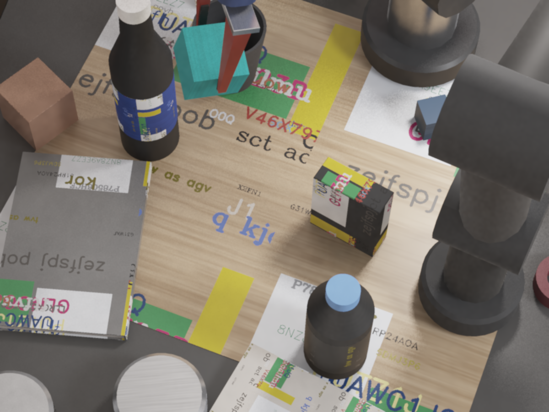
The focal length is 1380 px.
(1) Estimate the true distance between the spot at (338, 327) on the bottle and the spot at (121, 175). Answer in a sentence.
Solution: That's roughly 30.5 cm.
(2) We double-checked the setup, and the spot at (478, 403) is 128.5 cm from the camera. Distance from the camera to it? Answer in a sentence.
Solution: I'll go with the given 128.5 cm.
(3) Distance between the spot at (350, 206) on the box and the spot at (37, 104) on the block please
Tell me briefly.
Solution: Straight line: 33.1 cm.
